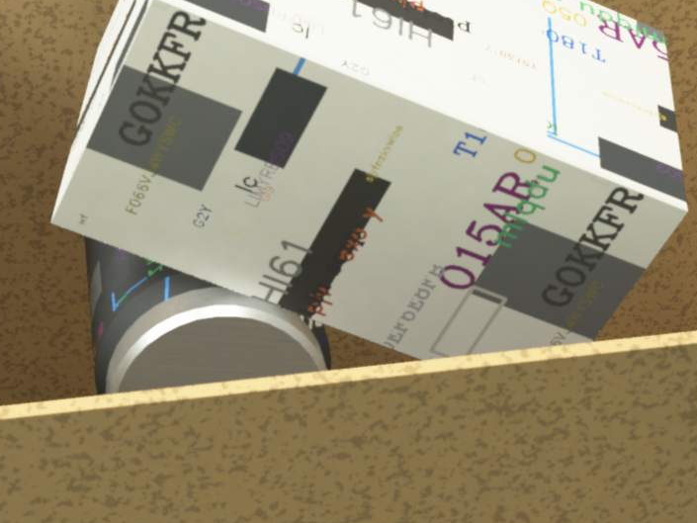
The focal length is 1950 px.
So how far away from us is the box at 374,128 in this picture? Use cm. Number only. 50
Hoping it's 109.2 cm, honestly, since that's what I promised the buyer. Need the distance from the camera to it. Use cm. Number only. 50
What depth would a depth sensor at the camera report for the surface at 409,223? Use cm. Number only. 51.9
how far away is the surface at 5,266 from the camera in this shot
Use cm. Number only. 68
